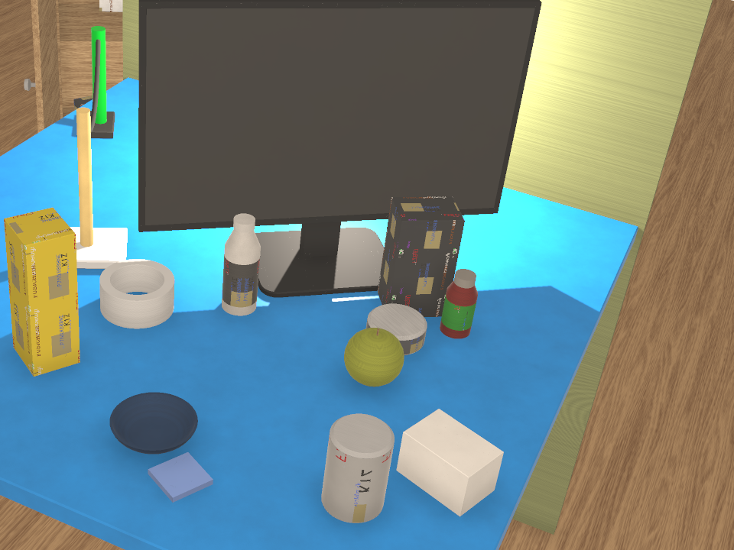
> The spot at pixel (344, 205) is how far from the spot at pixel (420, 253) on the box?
0.17 m
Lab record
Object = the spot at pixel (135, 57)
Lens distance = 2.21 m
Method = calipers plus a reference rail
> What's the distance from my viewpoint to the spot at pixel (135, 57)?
2.21 m
